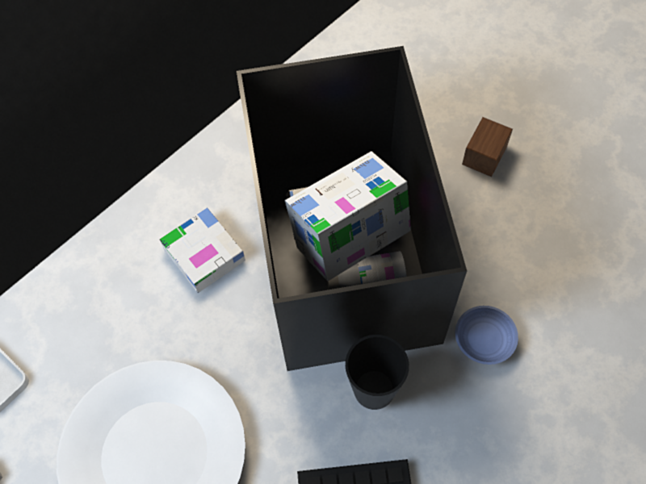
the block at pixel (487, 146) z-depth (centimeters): 109
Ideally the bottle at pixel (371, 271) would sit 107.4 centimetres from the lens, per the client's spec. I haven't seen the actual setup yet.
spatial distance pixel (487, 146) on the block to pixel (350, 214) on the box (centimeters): 32.3
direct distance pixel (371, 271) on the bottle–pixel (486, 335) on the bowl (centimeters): 16.7
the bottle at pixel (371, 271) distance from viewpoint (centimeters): 100.8
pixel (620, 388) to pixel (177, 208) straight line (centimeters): 62.4
